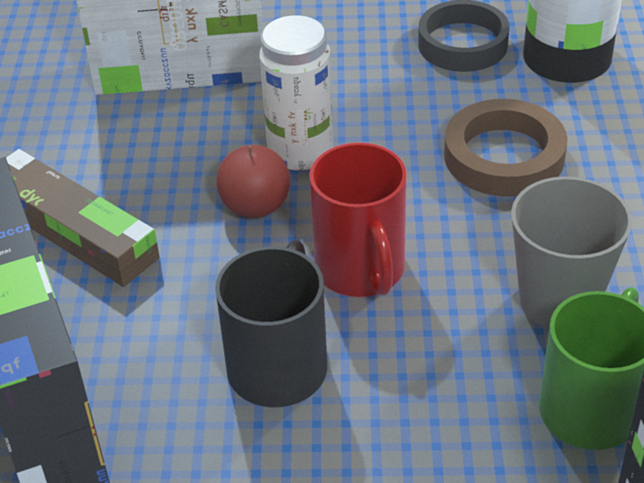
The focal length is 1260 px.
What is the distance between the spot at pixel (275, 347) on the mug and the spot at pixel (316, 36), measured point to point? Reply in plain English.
They're about 0.303 meters apart.
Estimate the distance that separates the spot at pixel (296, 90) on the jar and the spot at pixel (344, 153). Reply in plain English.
They're about 0.092 meters apart.
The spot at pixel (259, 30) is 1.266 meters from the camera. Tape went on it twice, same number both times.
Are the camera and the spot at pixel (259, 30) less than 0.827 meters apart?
No
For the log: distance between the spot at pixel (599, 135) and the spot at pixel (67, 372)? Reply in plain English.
It comes to 0.624 meters.
